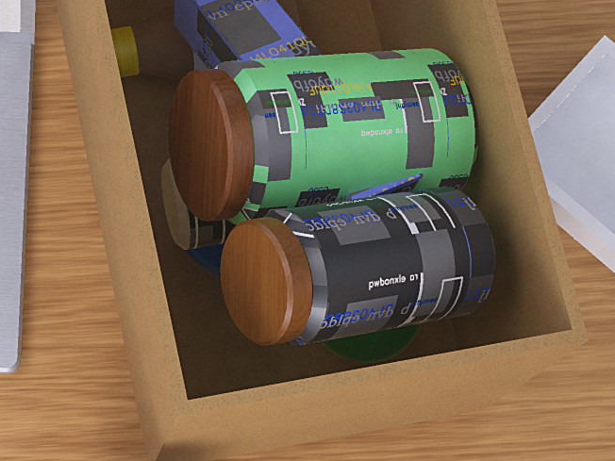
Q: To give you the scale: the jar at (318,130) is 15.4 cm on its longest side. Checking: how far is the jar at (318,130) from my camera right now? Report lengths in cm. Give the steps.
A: True size ≈ 15.4 cm (given)
Endpoints: (170, 151), (475, 106)
Size in the image = sqrt((475 - 170)^2 + (151 - 106)^2) = 308 px
Focal length ≈ 1870 px
Depth = focal length * true size / size in the image = 1870 * 15.4 / 308 = 93.5 cm
